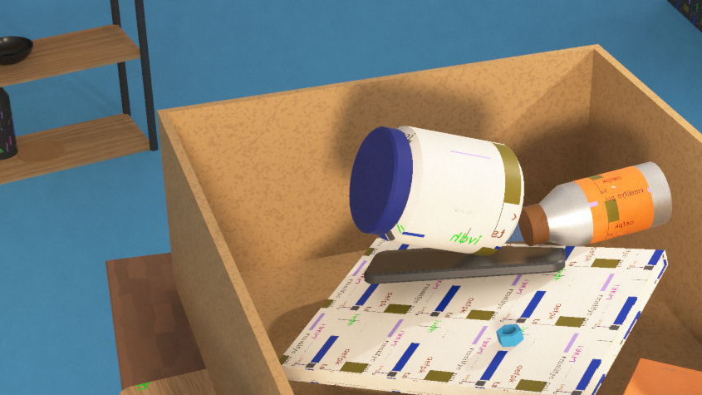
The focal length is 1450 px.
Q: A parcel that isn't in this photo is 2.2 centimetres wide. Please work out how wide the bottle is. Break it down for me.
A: Distance from the camera ≈ 108.5 cm
Opposite edges: (586, 178), (602, 239)
Size in pixels = √((602 - 586)² + (239 - 178)²) = 63 px
Real size = distance from the camera · size in pixels / focal length = 108.5 · 63 / 1450 = 4.7 cm
